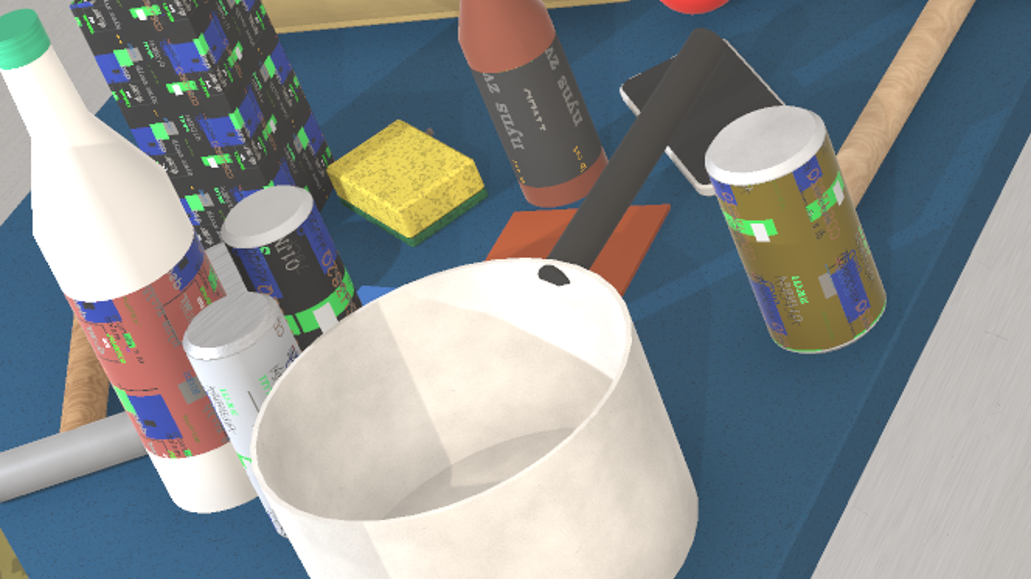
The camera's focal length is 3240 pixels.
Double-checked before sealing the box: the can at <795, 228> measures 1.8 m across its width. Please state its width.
That 1.8 m doesn't fit this picture. I'd estimate 0.06 m.
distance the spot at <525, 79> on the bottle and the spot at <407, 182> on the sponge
Roughly 0.12 m.
